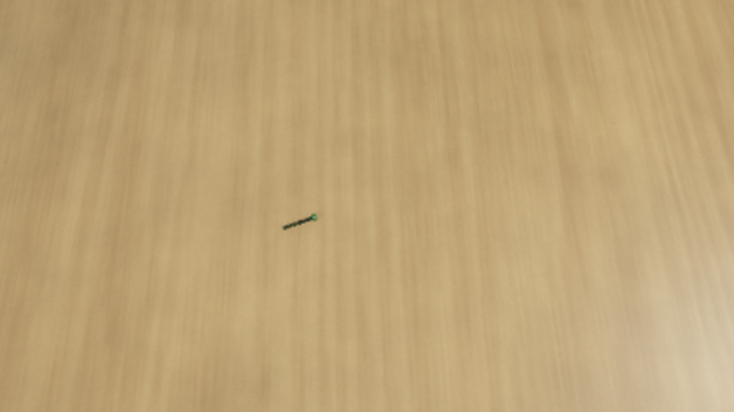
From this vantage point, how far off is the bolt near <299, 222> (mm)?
402 millimetres.
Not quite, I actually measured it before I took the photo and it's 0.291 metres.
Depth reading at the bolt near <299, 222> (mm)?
291 millimetres.
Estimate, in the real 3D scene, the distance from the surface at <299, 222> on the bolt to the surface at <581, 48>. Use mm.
159 millimetres.
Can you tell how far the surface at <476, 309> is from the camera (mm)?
276 millimetres.
